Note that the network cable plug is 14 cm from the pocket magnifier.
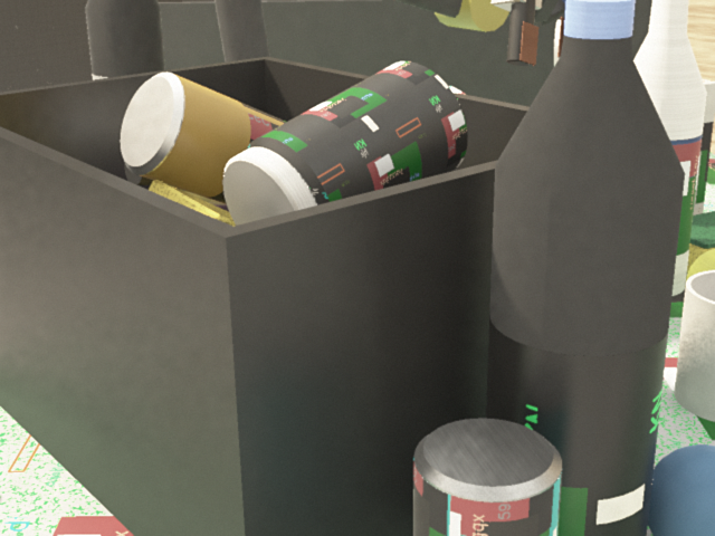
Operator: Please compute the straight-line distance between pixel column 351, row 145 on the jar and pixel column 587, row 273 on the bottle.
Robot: 17 cm
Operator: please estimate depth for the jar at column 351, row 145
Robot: 55.5 cm
